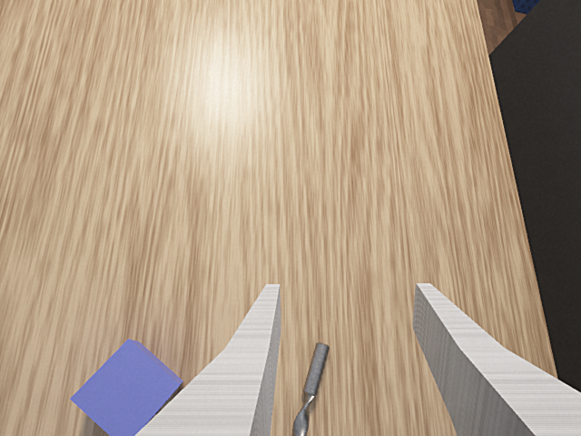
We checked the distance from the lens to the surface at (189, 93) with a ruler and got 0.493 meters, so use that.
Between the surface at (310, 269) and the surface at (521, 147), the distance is 0.554 meters.
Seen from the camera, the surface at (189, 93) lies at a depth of 0.493 meters.
